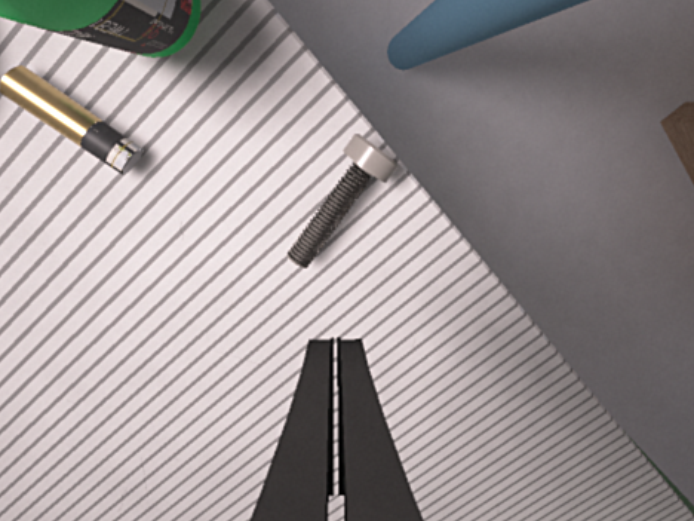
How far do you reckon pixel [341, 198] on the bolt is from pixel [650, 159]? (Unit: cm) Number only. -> 136.5
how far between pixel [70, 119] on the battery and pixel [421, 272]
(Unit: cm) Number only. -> 21.6
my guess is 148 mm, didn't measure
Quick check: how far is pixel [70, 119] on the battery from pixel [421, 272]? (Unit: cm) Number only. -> 21.6
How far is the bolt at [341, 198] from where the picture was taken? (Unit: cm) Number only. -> 22.3
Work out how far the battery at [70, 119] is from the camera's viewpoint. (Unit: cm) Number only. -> 20.1
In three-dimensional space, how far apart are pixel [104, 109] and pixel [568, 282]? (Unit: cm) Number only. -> 142.7
